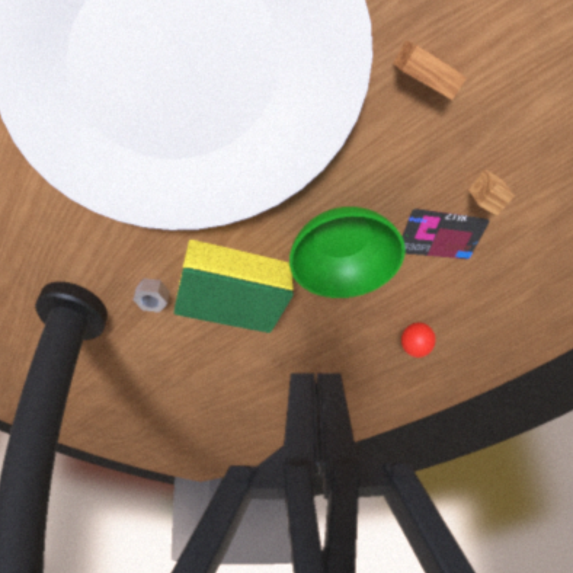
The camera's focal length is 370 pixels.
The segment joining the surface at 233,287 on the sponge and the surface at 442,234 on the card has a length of 201 millimetres.
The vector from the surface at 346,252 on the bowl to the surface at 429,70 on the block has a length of 182 millimetres.
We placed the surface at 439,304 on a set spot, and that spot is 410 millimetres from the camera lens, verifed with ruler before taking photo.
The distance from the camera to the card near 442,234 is 328 millimetres.
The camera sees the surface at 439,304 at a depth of 410 millimetres.
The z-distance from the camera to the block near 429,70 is 196 millimetres.
